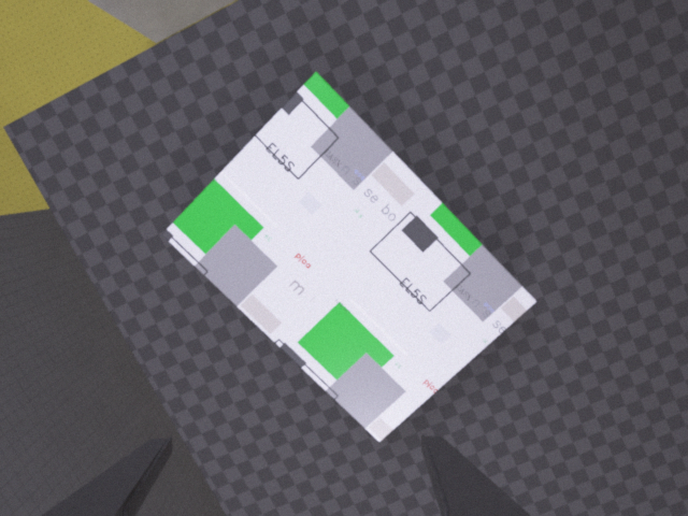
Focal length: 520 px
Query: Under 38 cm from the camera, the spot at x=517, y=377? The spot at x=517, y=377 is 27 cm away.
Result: yep
